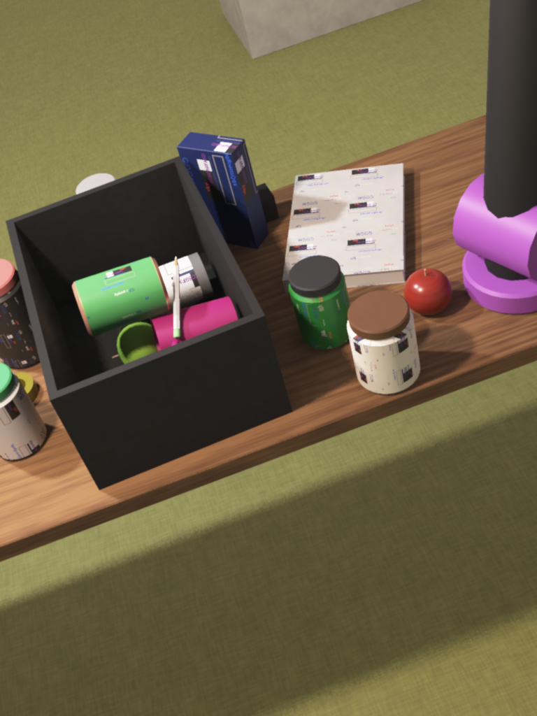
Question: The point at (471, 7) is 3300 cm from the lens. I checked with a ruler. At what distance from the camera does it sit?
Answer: 3300 cm can't be right. It looks like about 3301 millimeters.

